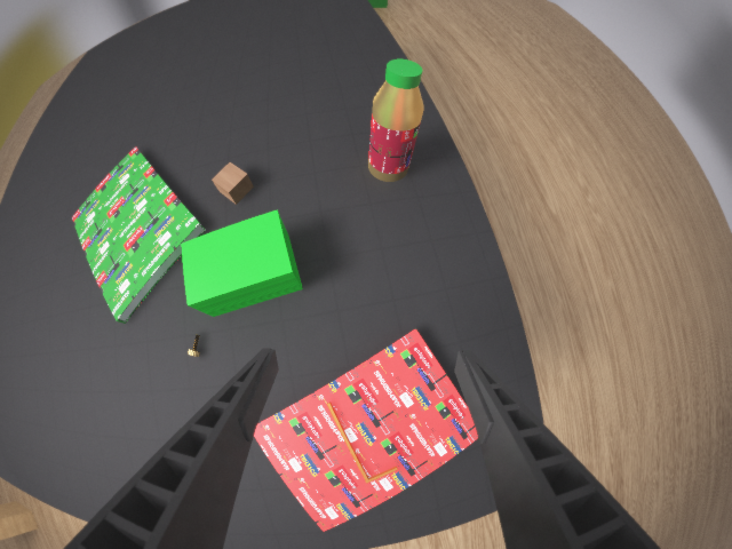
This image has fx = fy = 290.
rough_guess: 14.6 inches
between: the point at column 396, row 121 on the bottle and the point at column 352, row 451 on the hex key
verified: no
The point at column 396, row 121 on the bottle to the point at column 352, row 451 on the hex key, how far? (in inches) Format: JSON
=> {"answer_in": 11.3}
